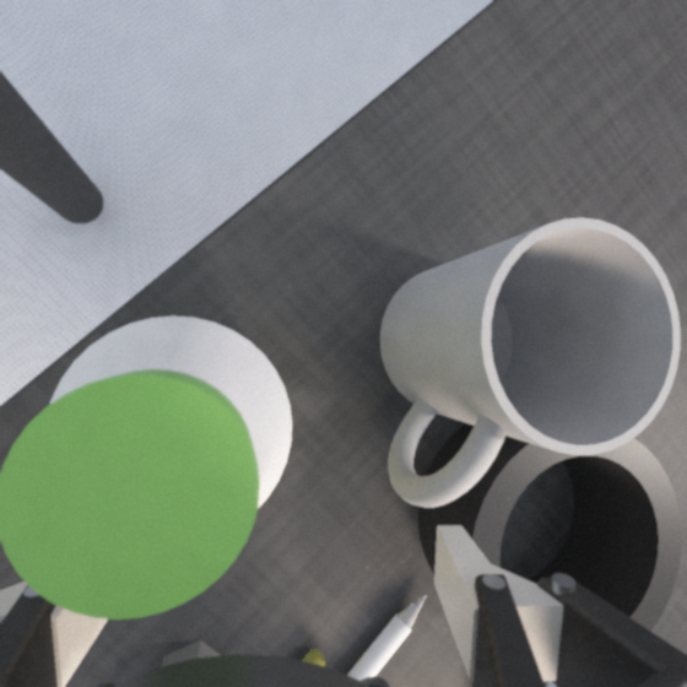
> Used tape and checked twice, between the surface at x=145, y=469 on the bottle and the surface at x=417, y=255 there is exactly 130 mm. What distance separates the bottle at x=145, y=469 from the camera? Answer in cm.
4 centimetres.
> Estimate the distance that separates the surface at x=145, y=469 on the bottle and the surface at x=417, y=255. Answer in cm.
13 centimetres.
